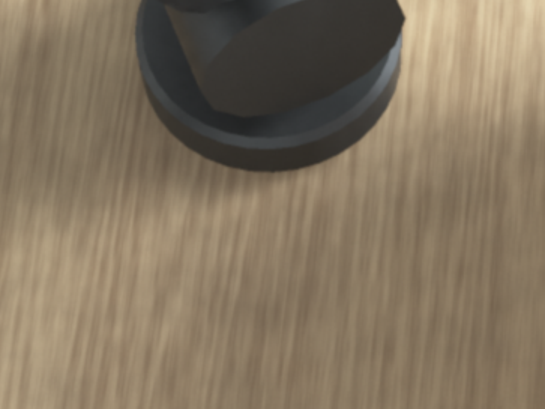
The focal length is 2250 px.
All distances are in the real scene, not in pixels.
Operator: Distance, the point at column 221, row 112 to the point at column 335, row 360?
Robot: 13.6 cm.
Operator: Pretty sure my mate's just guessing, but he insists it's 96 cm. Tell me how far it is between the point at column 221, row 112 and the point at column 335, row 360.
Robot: 13.6 cm.
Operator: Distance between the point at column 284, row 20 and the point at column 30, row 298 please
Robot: 20.5 cm.
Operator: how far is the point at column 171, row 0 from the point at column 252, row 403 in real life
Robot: 20.4 cm.
